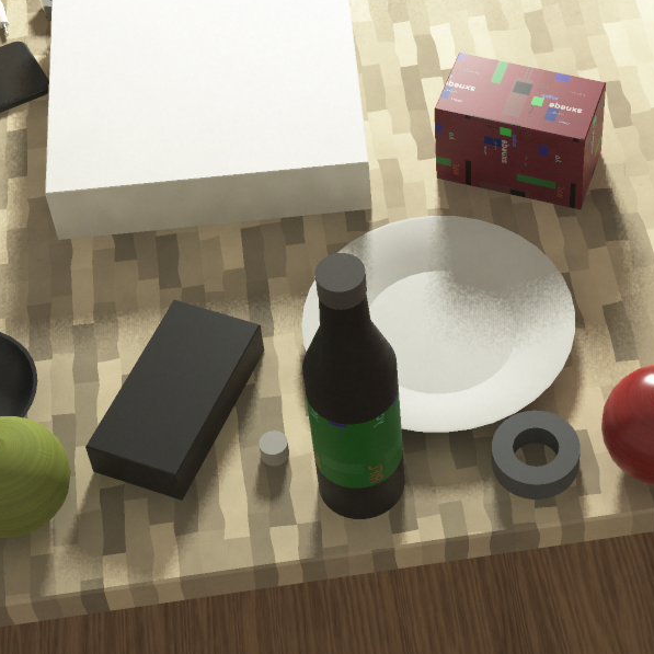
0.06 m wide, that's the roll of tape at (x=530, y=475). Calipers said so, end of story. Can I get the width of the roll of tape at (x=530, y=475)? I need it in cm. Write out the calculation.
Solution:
Physical span = 6.0 cm (given)
No estimate is needed, so the answer is 6.0 cm.
